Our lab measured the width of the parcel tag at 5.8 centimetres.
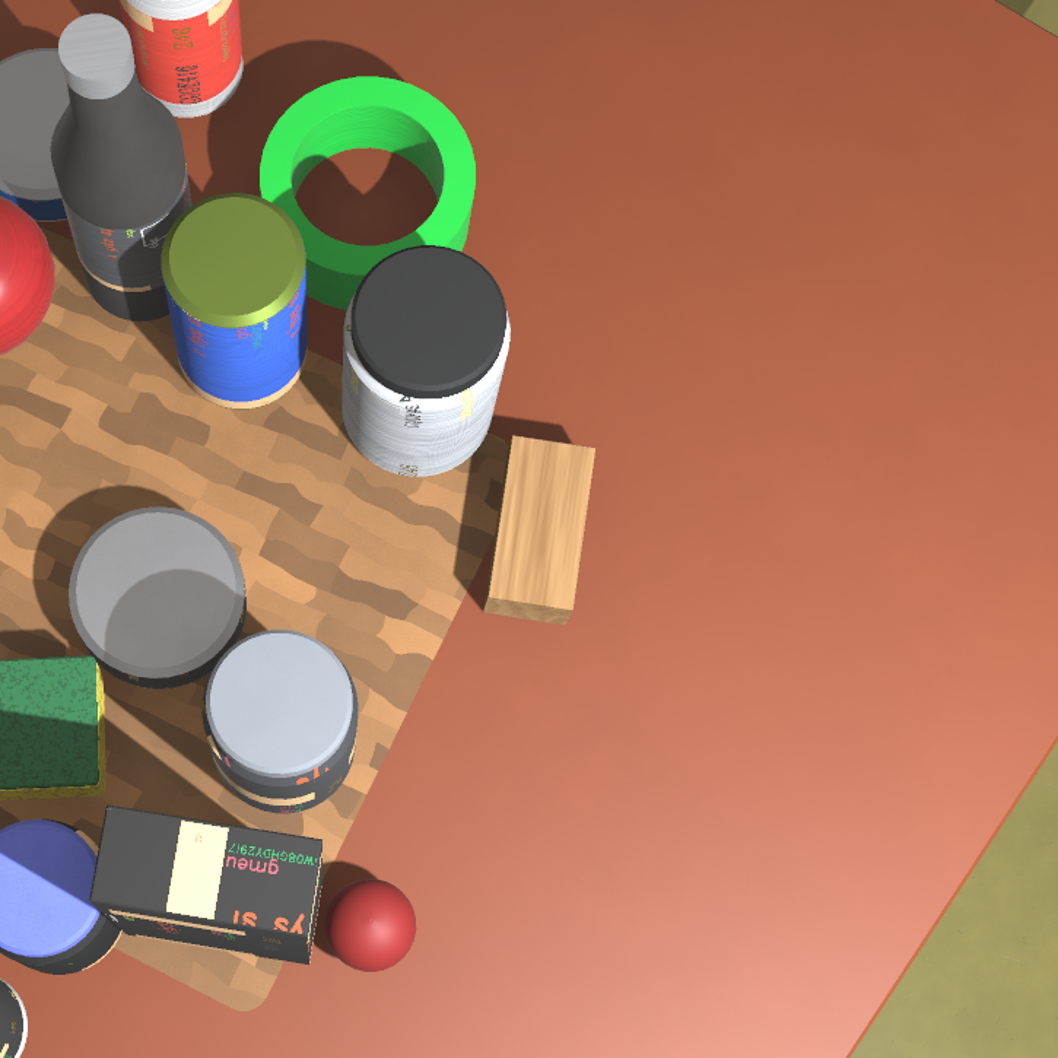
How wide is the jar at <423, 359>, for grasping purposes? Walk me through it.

Depth ≈ 93.9 cm
Endpoints: (343, 347), (501, 374)
Apparent span = sqrt((501 - 343)^2 + (374 - 347)^2) = 160 px
Focal length ≈ 2080 px
Real span = depth * apparent span / focal length = 93.9 * 160 / 2080 = 7.2 cm
